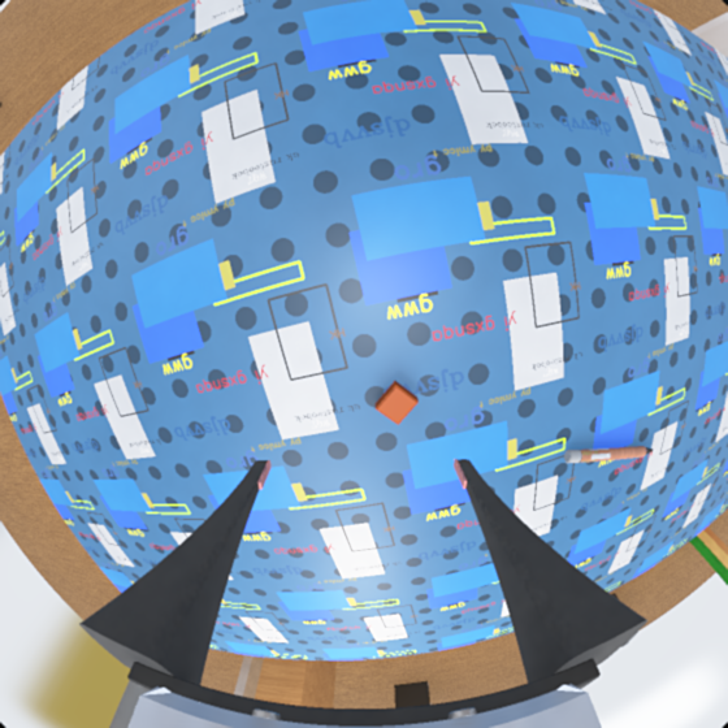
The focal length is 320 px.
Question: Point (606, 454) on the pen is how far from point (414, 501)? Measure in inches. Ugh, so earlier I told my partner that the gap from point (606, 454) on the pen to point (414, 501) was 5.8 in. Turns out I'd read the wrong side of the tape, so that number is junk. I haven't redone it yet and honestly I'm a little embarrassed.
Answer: Around 6.8 in.

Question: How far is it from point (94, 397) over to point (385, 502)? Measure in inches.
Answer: Roughly 10.7 in in a straight line.

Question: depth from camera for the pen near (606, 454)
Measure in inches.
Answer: Roughly 8.3 in from the viewpoint.

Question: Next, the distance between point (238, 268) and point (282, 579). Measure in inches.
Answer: Straight line: 11.6 in.

